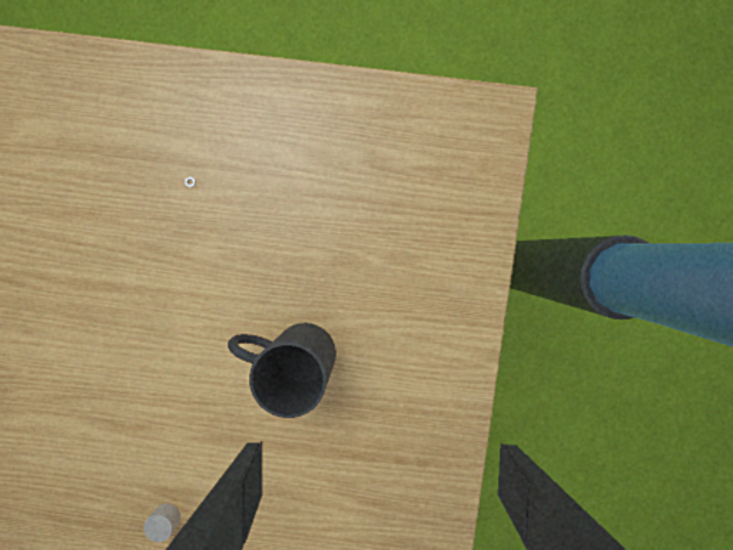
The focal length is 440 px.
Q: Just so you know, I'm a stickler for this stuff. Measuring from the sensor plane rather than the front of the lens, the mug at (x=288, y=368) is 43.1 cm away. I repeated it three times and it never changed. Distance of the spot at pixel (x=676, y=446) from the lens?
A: 116.4 cm.
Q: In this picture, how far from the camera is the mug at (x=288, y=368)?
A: 43.1 cm.
